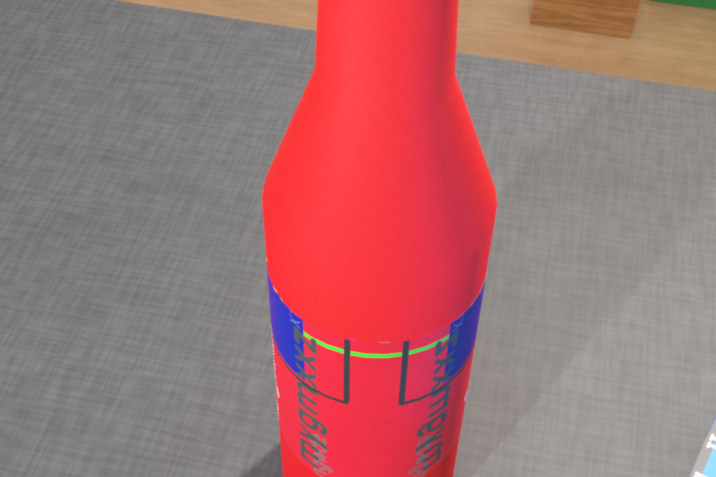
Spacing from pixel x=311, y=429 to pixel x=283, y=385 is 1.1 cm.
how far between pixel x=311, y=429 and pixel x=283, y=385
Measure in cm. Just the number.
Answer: 1.1
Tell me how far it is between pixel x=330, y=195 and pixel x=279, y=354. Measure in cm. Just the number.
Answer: 5.3
